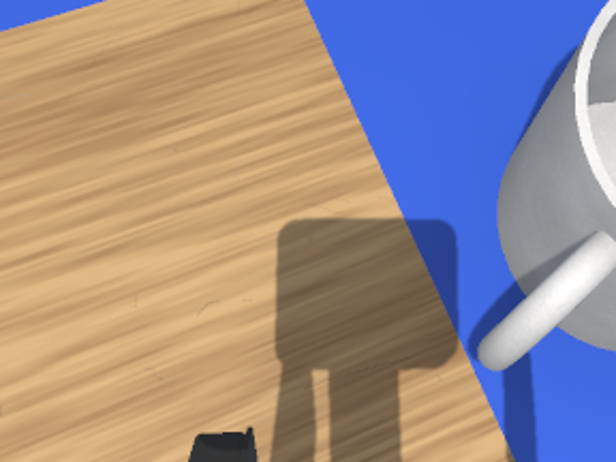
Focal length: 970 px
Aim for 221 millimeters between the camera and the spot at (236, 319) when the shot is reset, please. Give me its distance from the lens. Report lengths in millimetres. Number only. 294
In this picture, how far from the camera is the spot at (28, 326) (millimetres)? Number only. 291
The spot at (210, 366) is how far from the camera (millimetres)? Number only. 289
